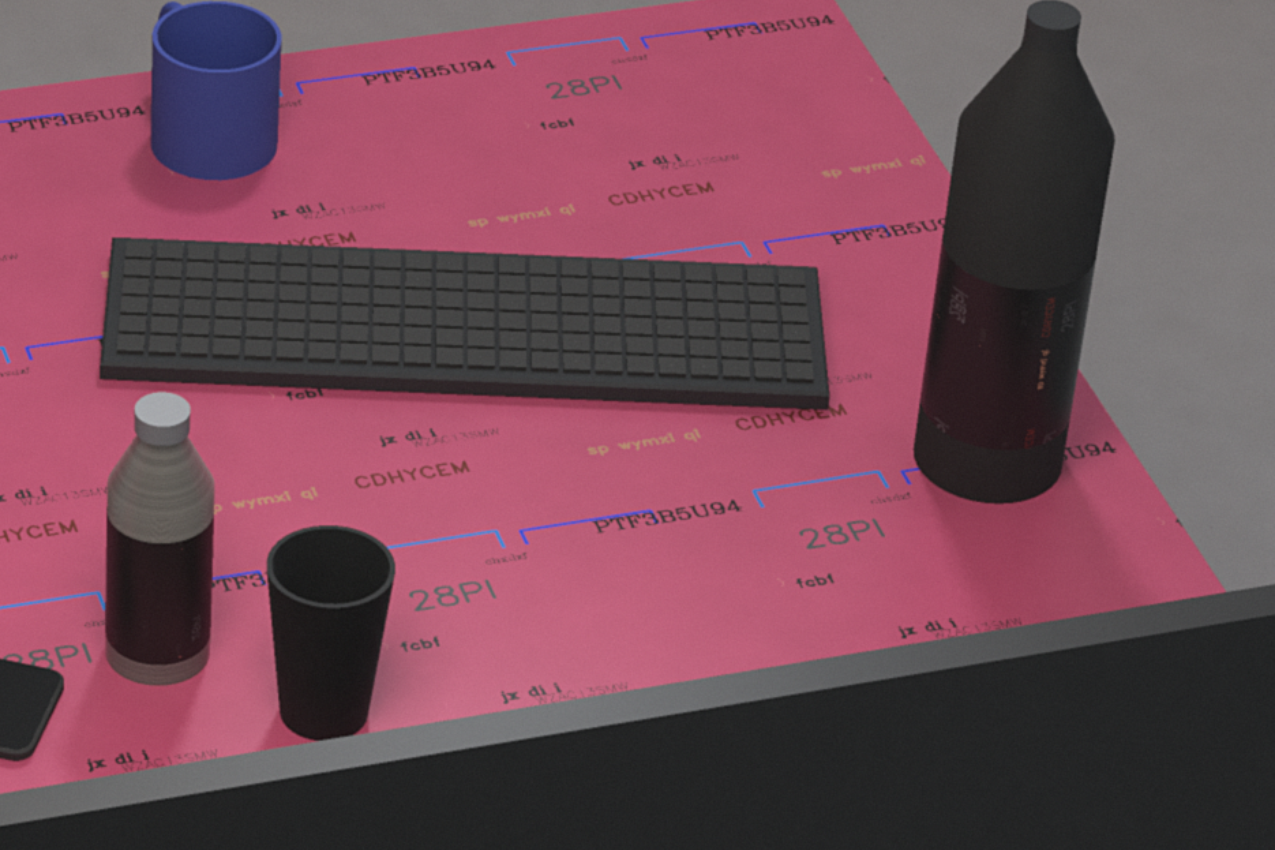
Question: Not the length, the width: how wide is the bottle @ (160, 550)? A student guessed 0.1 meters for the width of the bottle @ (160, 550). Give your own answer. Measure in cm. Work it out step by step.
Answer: Distance ≈ 271.4 cm
Edges: (107, 538), (213, 540)
Span in the image = √((213 − 107)² + (540 − 538)²) = 106 px
Focal length ≈ 5010 px
Physical span = distance × span in the image / focal length = 271.4 × 106 / 5010 = 5.7 cm
